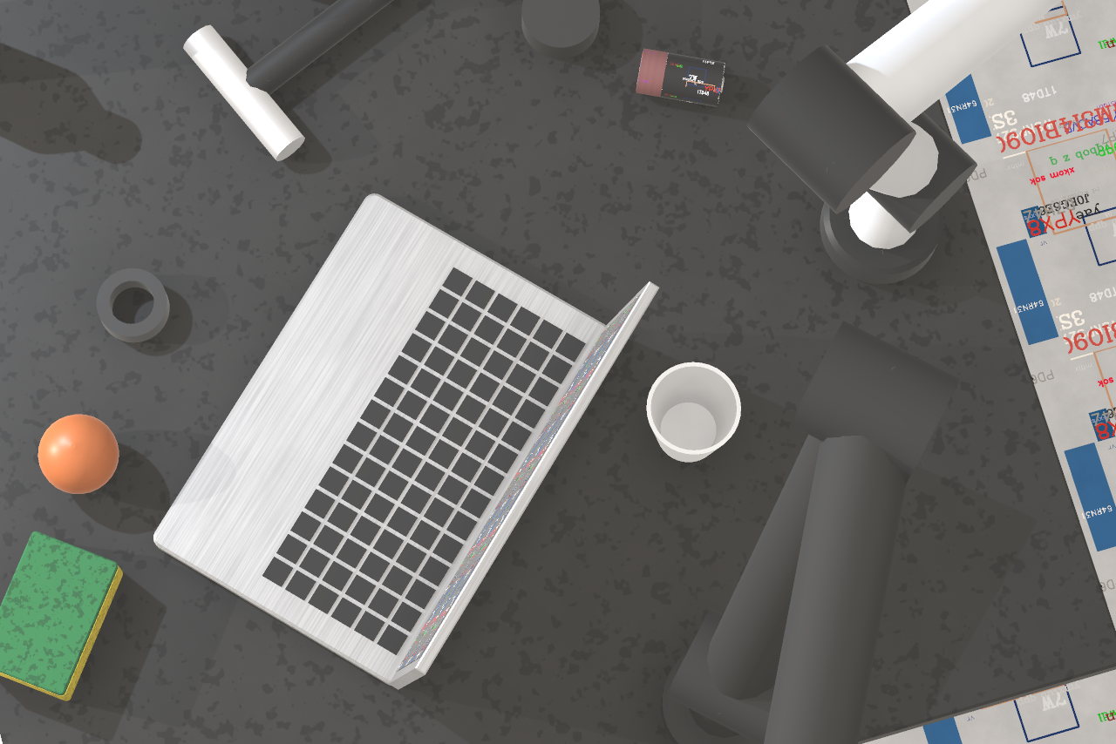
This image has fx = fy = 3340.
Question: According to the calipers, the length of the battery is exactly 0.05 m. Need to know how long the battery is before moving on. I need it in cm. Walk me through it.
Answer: True span ≈ 5.0 cm (your figure)
So the length is 5.0 cm.
